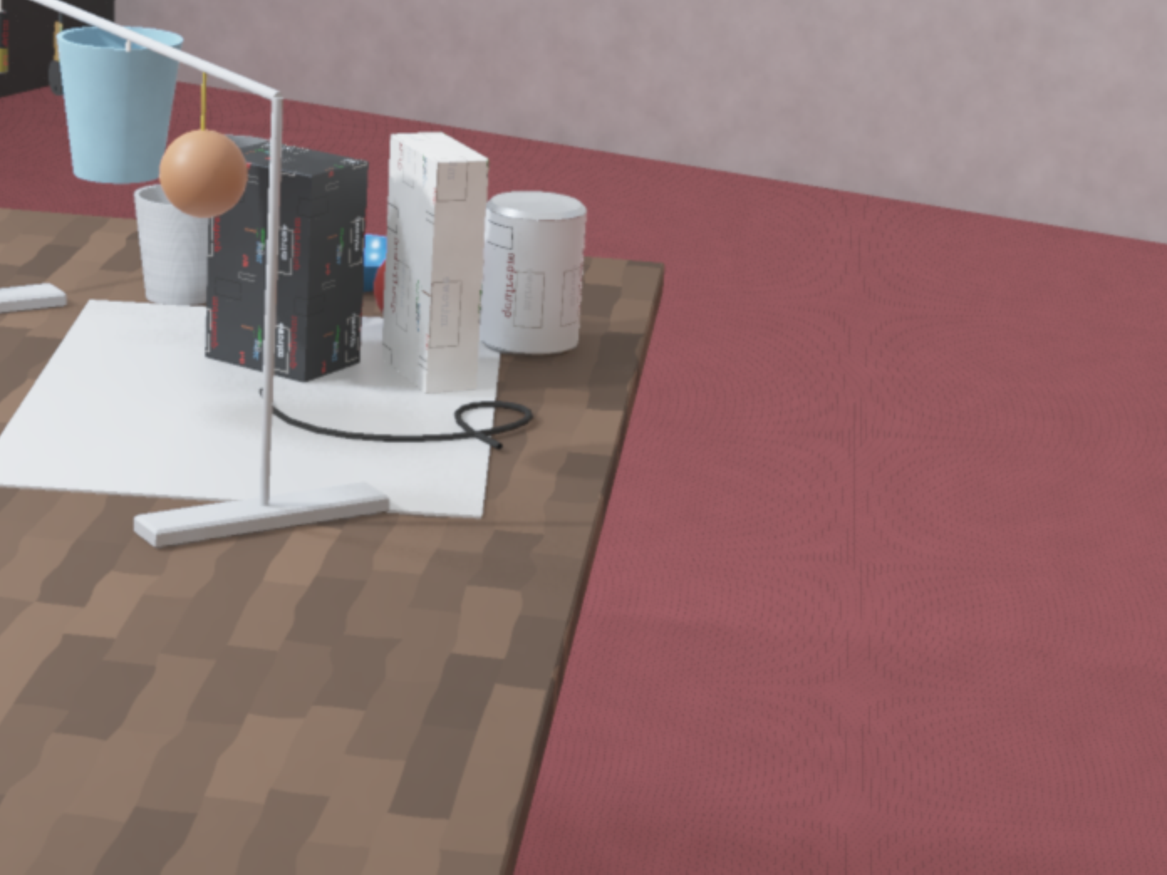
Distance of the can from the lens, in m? around 2.04 metres
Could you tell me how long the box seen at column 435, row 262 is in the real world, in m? around 0.18 metres
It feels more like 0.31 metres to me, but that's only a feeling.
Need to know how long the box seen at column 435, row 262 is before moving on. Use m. around 0.18 metres
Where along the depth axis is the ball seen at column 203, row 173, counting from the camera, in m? around 1.7 metres
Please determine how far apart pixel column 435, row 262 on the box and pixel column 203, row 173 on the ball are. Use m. around 0.28 metres
